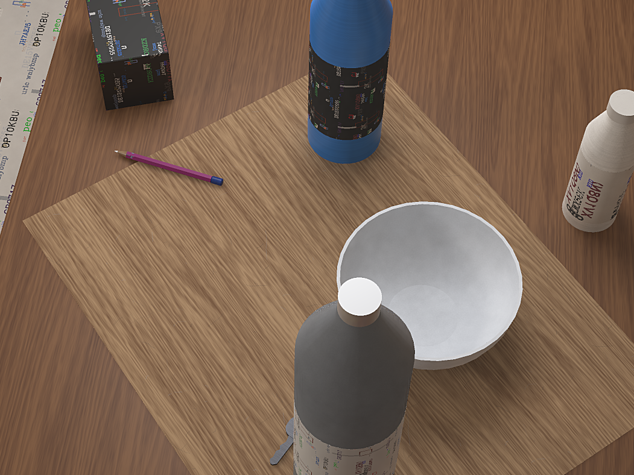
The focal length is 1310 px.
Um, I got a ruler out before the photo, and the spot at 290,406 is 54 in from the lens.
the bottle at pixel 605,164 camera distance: 55 in
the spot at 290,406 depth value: 54 in
